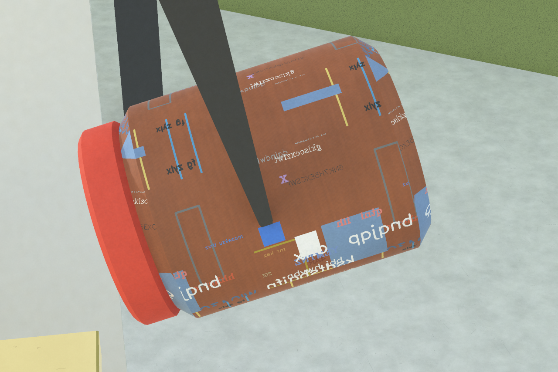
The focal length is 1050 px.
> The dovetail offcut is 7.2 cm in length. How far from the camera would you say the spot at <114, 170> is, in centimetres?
34.8
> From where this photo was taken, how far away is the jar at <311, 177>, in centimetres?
34
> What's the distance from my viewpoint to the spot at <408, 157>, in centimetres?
34.3
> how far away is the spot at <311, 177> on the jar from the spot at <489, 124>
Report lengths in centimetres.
289
